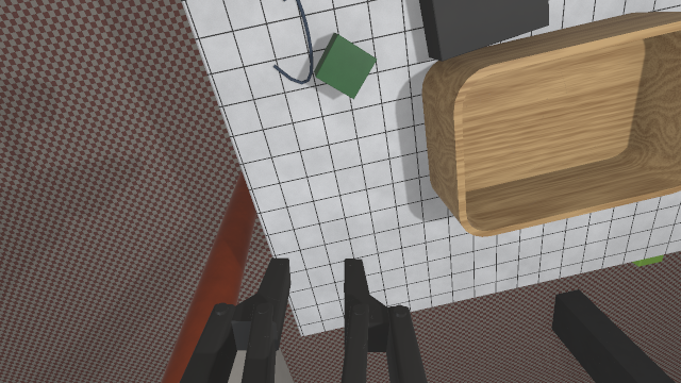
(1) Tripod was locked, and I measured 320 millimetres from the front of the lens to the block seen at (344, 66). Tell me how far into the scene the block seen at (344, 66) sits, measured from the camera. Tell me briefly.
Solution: According to the information above, 320 millimetres.
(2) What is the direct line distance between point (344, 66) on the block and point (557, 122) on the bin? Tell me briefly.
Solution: Straight line: 271 millimetres.
